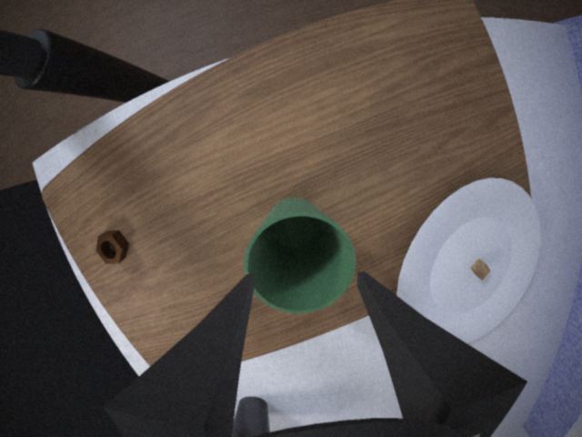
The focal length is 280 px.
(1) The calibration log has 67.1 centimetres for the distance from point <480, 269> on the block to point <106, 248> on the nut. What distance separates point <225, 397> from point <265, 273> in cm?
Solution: 23.1 centimetres
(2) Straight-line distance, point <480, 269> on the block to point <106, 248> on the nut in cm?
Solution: 67.1 centimetres
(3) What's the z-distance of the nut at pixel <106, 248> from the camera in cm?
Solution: 42.1 centimetres
